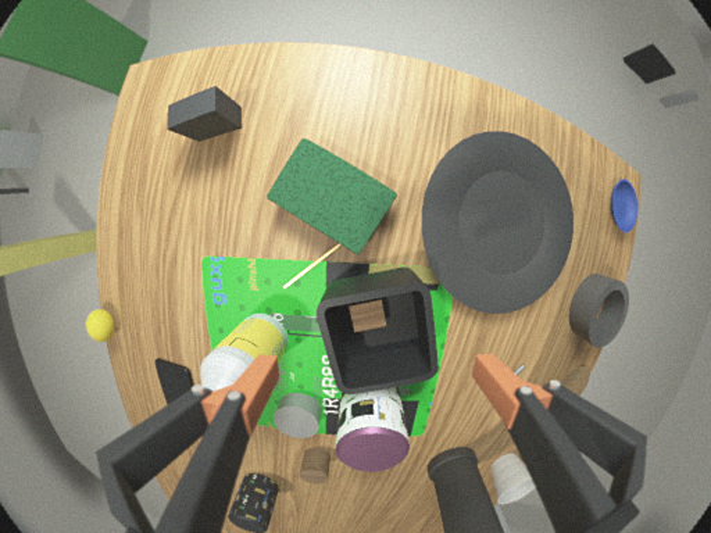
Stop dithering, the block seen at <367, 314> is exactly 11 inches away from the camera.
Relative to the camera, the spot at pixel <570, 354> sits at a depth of 12.3 inches.
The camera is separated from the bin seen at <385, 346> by 12.1 inches.
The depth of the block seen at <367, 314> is 11 inches.
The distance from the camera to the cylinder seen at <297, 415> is 11.8 inches.
